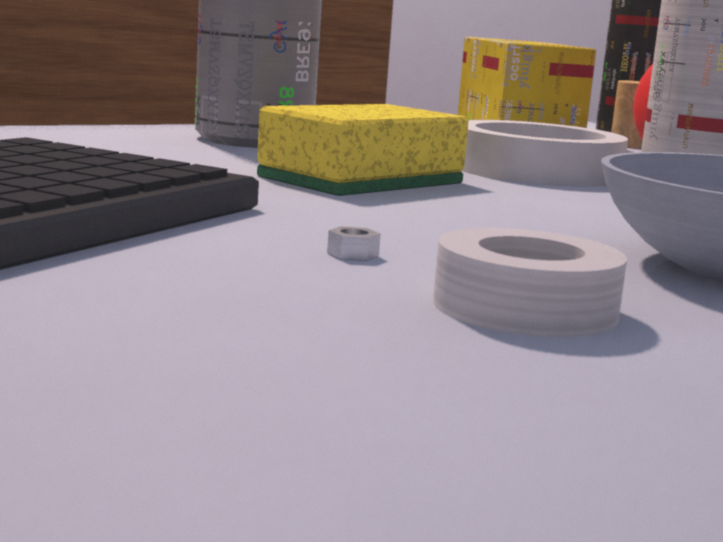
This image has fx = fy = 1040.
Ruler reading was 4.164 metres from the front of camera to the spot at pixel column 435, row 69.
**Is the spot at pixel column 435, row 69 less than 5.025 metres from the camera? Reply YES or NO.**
YES

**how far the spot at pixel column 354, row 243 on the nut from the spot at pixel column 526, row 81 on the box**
0.503 metres

